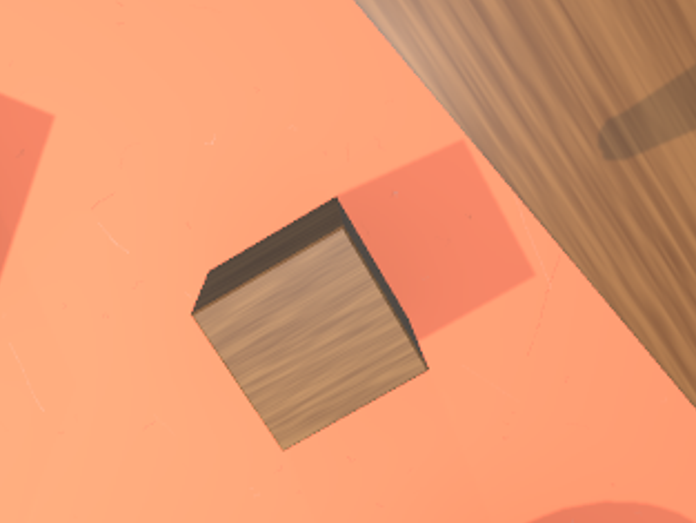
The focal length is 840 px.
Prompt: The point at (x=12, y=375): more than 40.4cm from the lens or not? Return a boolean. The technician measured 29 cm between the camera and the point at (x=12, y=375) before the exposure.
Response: False

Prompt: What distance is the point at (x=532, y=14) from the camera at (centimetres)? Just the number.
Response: 27.2

